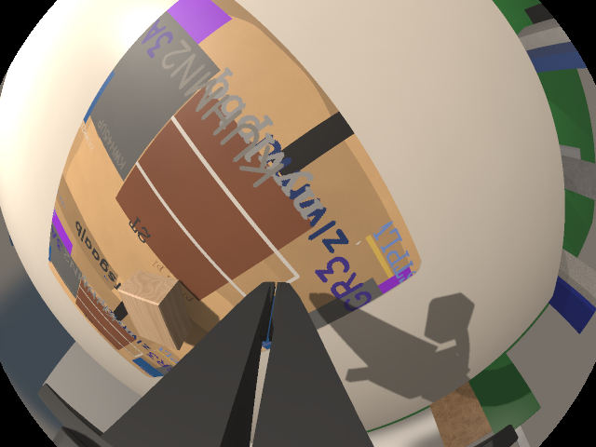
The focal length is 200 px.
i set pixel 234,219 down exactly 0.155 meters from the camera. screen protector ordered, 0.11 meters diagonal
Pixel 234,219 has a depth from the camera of 0.155 meters.
